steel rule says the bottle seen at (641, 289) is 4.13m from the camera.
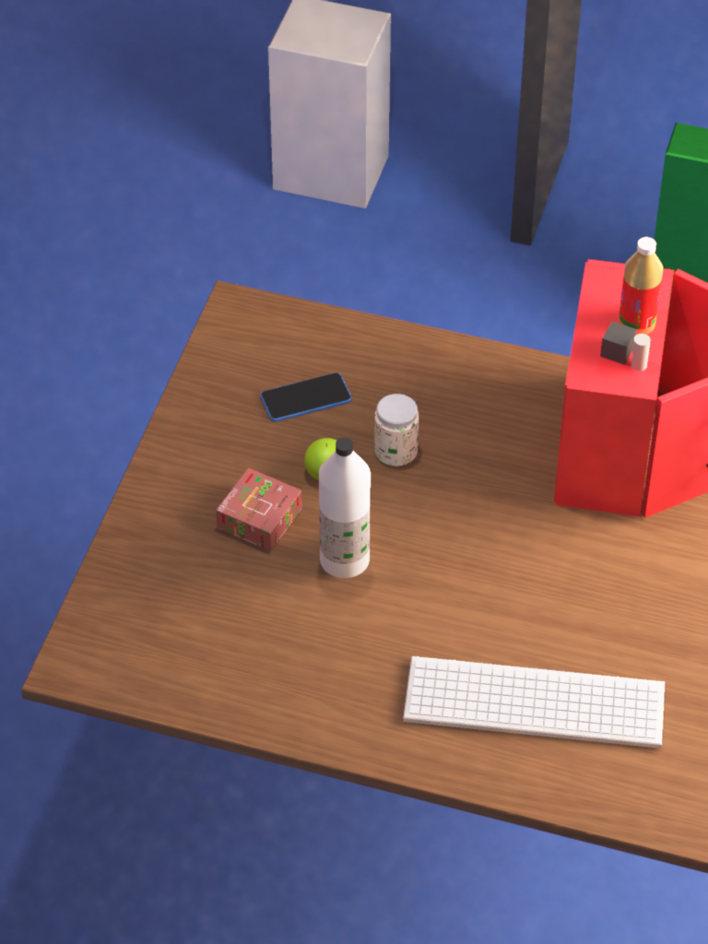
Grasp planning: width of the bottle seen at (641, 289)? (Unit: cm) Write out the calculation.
Depth = 413.0 cm (from the question)
Edge pixels: (622, 283), (659, 288)
Size in the image = √((659 - 622)² + (288 - 283)²) = 37 px
Focal length ≈ 2400 px
True size = depth × size in the image / focal length = 413.0 × 37 / 2400 = 6.4 cm
